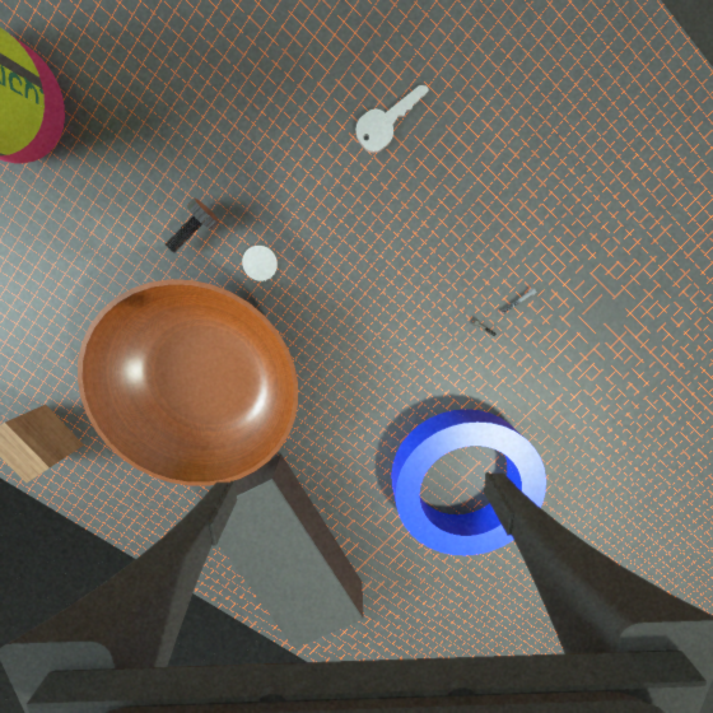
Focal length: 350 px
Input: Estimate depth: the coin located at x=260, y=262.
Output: 23.7 cm
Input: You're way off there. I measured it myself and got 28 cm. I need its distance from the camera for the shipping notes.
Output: 28 cm
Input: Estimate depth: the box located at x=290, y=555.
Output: 30.1 cm
